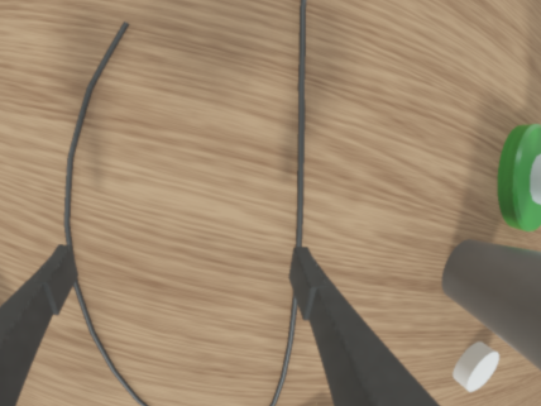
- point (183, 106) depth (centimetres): 15.9
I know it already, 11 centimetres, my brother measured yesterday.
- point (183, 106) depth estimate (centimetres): 11
